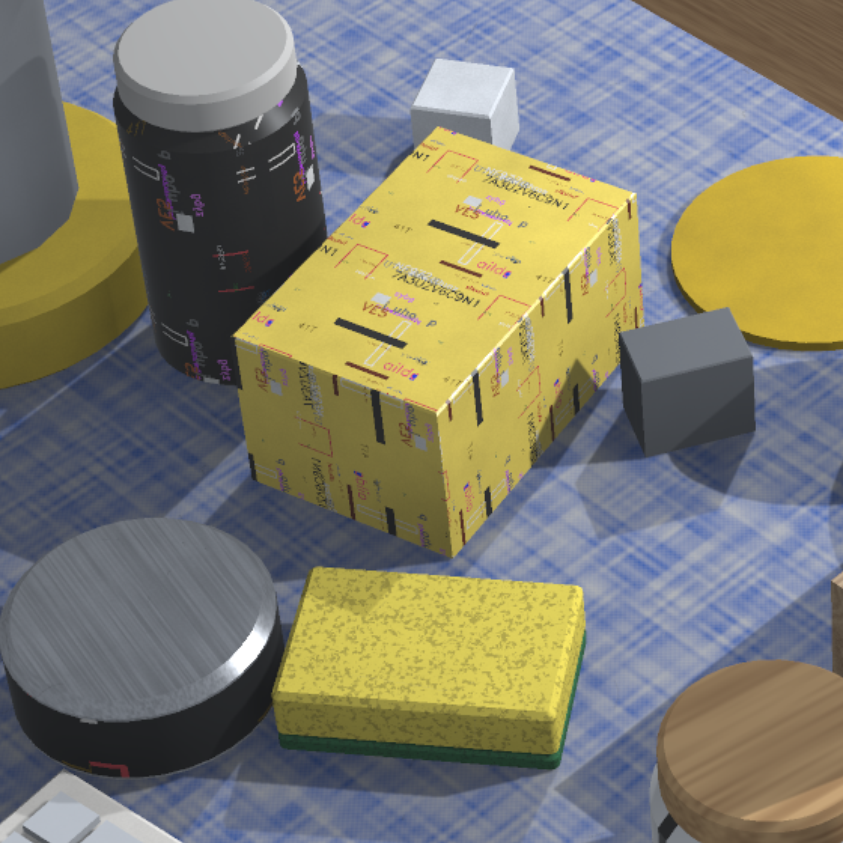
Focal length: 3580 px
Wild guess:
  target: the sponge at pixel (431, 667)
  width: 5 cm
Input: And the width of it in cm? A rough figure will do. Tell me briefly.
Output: It measures about 6 cm.
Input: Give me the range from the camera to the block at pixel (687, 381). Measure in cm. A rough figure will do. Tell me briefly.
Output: Depth: 117 cm.
